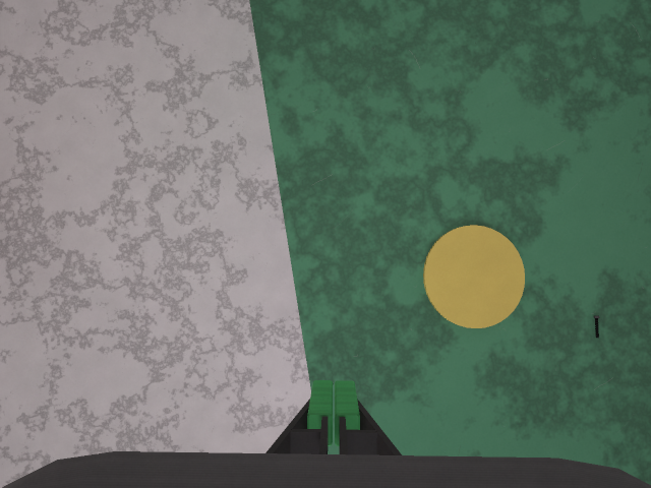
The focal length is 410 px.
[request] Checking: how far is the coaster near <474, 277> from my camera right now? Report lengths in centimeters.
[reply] 37.9 cm
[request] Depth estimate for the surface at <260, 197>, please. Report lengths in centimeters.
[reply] 125 cm
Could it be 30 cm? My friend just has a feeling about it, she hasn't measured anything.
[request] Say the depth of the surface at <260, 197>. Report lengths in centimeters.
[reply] 125 cm
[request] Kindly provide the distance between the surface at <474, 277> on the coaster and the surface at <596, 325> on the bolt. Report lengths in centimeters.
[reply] 12.5 cm
